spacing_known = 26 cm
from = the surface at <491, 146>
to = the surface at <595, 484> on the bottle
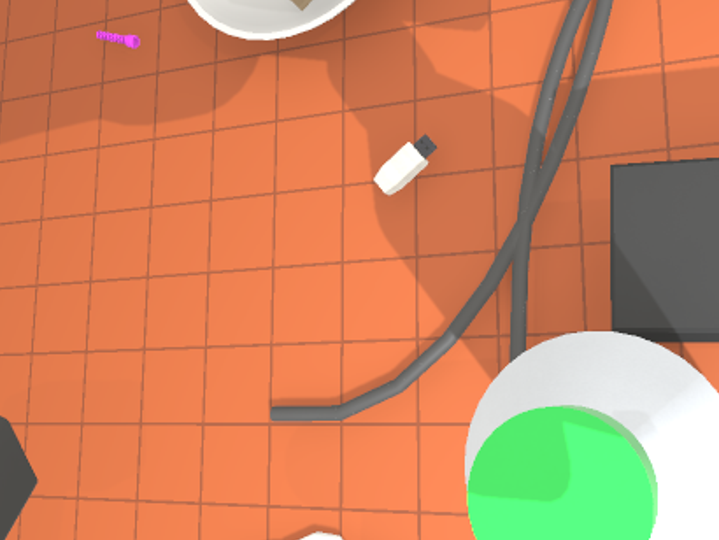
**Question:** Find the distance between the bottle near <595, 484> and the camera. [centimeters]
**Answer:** 14.9 centimeters

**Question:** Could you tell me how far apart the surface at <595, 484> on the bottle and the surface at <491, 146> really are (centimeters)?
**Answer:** 26 centimeters

